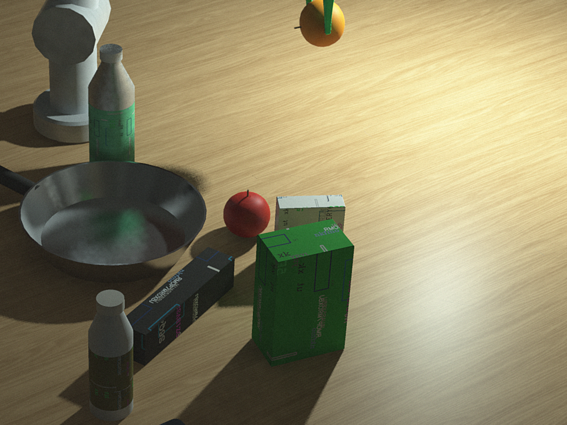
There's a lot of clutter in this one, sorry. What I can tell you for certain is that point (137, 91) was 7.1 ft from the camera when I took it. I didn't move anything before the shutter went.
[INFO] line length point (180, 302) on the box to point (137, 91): 1.8 ft
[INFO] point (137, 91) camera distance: 7.1 ft
